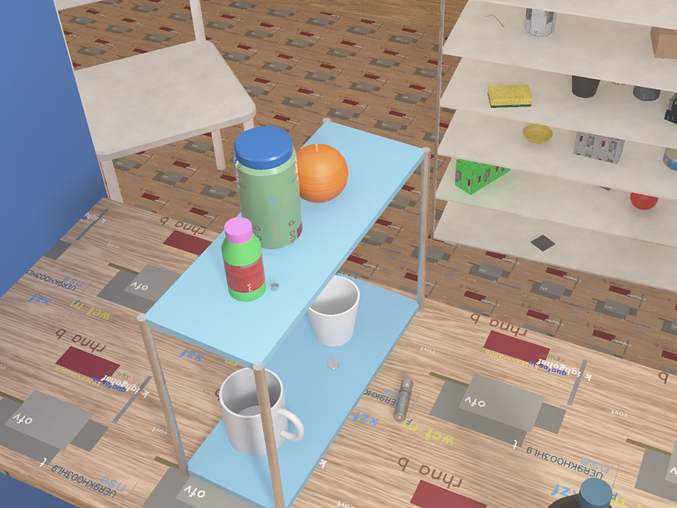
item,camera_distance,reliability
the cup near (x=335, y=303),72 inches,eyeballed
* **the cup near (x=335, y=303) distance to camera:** 55.7 inches.
